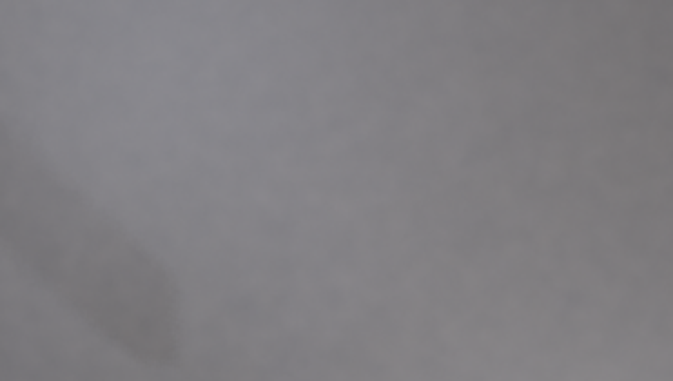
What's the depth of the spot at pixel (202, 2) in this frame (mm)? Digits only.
111

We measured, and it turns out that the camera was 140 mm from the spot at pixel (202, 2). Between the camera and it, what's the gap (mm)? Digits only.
140

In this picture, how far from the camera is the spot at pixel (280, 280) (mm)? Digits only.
142

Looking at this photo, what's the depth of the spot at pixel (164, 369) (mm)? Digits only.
138

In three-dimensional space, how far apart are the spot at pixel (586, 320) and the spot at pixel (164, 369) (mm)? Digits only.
117

